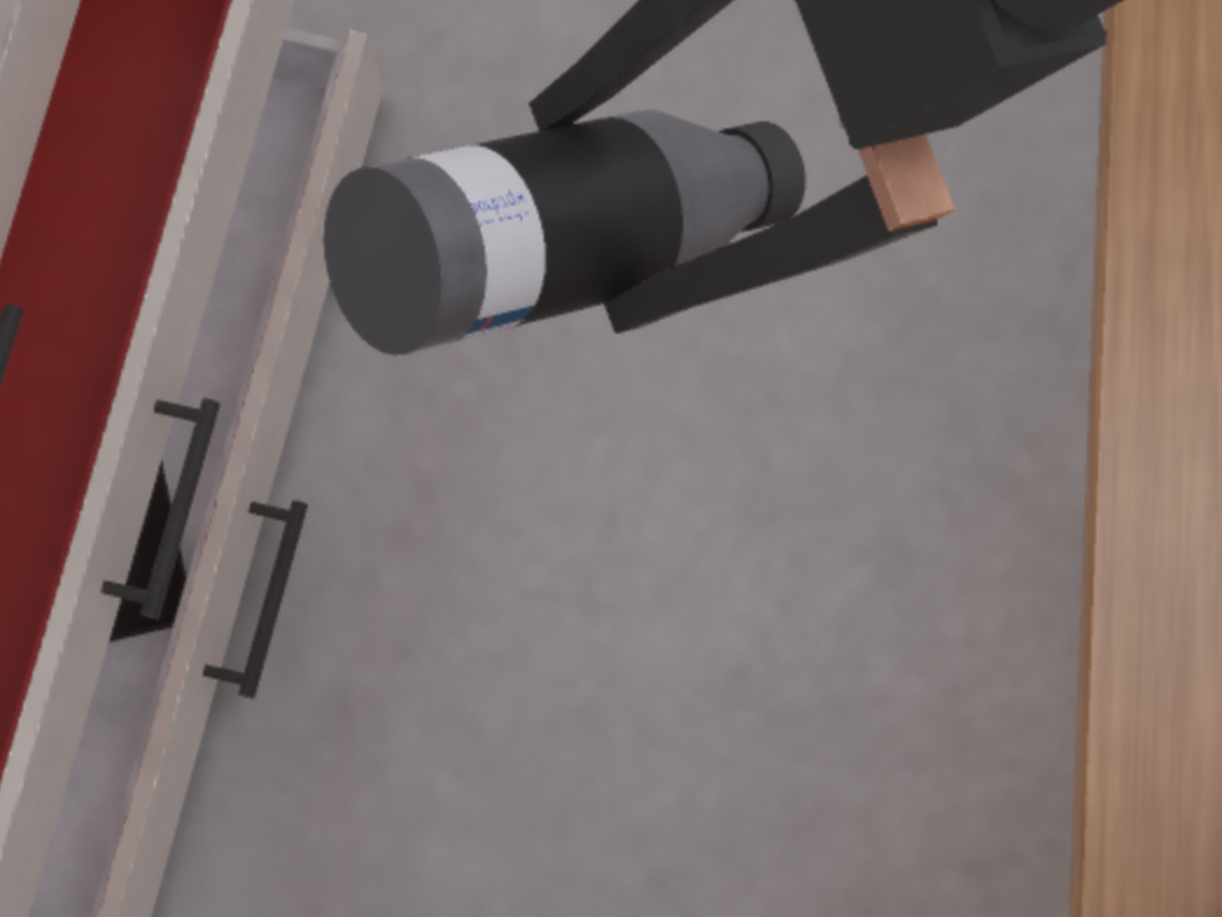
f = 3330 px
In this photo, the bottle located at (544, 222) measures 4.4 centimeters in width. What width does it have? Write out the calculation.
Actual size ≈ 4.4 cm, as given
Answer: 4.4 cm
